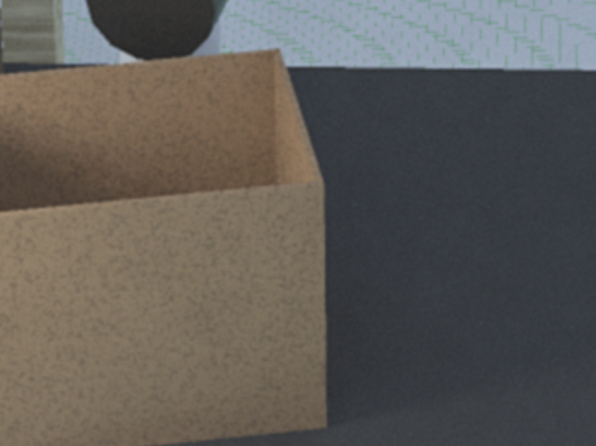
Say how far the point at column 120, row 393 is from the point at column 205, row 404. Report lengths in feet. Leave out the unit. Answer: 0.2
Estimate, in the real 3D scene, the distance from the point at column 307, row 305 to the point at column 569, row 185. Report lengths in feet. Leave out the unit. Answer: 1.4
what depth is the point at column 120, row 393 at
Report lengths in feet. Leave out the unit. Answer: 14.7
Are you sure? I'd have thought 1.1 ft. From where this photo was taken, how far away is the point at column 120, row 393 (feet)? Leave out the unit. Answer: 14.7
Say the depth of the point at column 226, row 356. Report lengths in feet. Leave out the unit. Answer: 14.7
